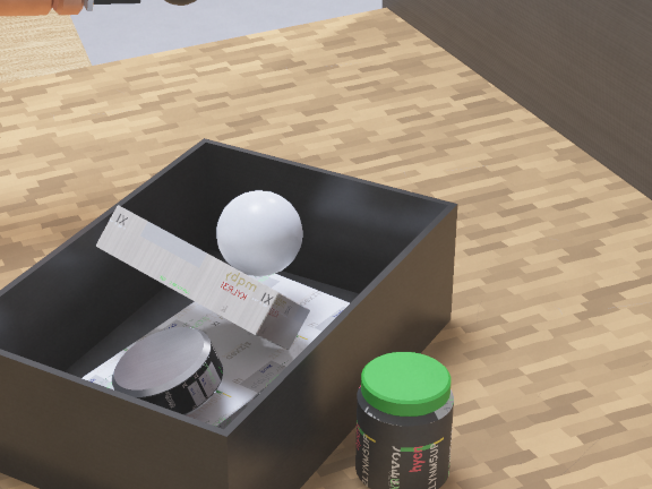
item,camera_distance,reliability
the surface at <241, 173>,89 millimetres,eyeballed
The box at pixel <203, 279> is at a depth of 1274 millimetres.
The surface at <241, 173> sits 1491 millimetres from the camera.
